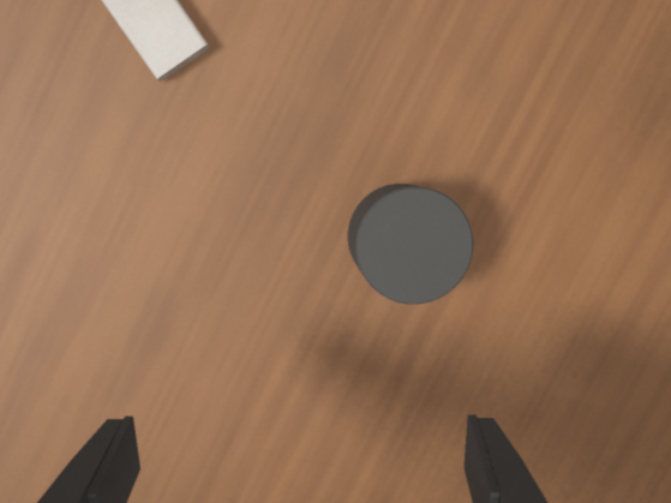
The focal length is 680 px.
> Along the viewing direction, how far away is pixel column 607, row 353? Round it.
24cm
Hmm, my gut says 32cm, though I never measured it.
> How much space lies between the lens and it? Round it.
24cm
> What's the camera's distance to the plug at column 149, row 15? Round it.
21cm
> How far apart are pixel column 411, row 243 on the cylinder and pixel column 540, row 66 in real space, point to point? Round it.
8cm
